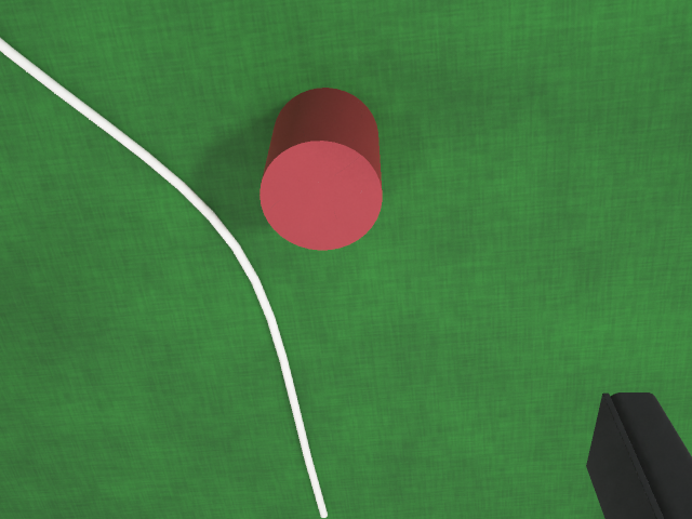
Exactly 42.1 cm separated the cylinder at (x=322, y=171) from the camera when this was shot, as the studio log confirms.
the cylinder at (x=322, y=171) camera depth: 42.1 cm
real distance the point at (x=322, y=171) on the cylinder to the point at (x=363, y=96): 8.5 cm
